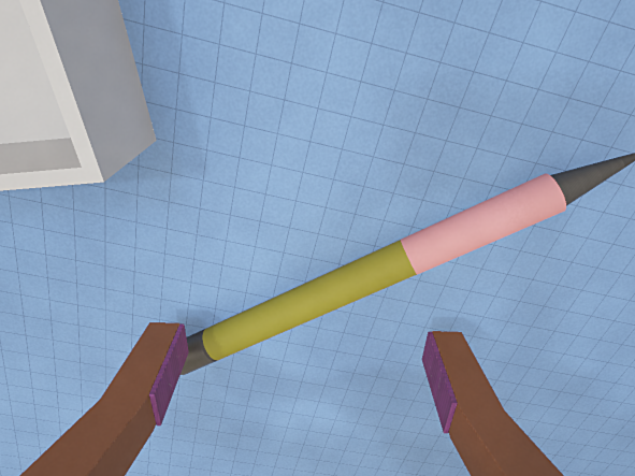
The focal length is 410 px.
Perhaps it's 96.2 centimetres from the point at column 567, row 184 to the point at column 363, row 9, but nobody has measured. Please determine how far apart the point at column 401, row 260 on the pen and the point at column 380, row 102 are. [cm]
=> 4.1
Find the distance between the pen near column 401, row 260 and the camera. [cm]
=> 11.2
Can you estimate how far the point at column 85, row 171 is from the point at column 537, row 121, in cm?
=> 10.5
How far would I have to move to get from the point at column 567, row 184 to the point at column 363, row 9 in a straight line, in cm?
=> 6.5
